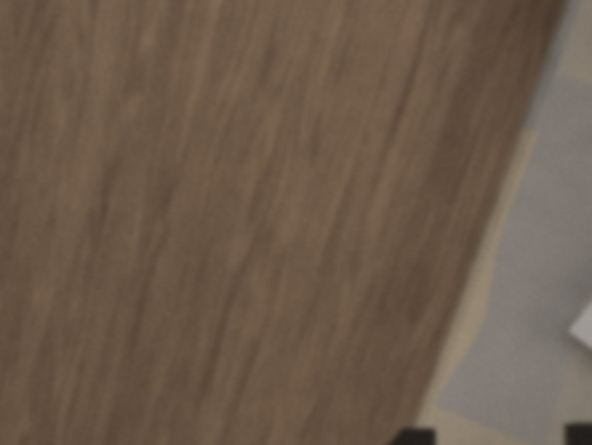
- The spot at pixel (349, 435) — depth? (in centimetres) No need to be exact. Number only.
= 105
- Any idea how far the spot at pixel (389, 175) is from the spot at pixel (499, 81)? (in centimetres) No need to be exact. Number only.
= 18
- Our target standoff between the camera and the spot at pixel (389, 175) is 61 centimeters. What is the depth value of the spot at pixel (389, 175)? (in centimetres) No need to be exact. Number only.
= 96
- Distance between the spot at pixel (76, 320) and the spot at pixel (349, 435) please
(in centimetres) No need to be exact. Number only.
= 40
